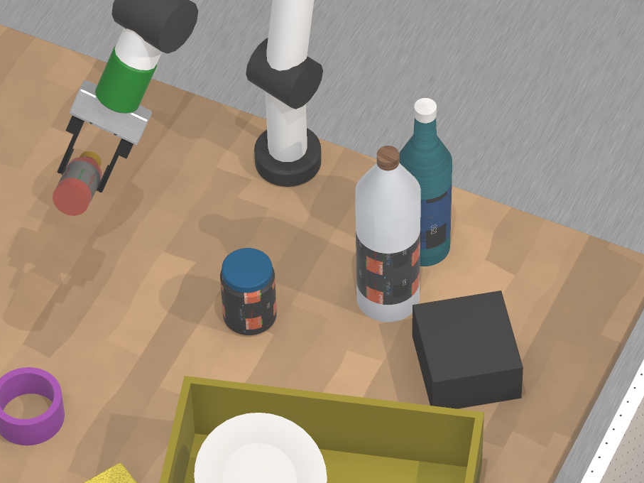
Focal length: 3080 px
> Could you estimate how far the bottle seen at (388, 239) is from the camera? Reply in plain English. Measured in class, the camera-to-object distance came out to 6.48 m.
From what you told me, 6.48 m.
